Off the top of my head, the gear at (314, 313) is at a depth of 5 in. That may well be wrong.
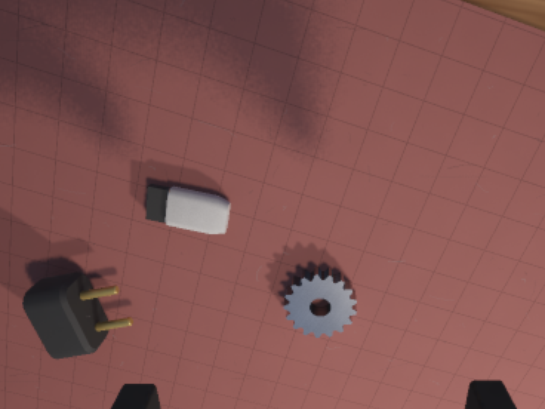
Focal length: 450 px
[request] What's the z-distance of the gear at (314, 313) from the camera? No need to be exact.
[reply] About 9 in
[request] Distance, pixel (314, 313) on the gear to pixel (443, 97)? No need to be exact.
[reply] About 5 in
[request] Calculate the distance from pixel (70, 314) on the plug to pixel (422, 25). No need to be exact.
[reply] About 8 in
